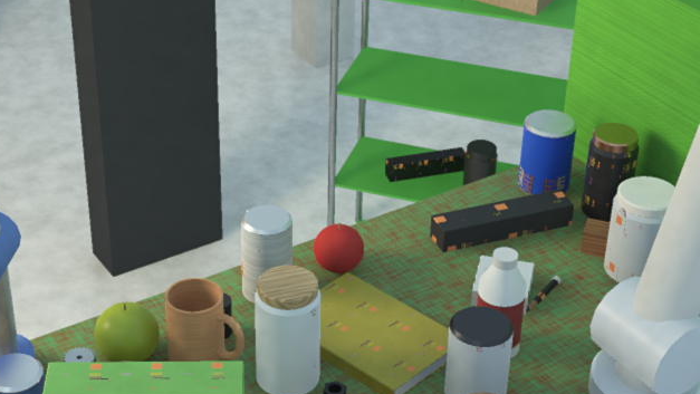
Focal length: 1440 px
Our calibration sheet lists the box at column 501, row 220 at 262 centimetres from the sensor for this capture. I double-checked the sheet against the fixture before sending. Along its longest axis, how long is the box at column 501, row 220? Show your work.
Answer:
Distance = 262.0 cm (as stated)
Edge pixels: (430, 235), (573, 206)
Apparent span = √((573 - 430)² + (235 - 206)²) = 146 px
Real span = distance × apparent span / focal length = 262.0 × 146 / 1440 = 26.6 cm
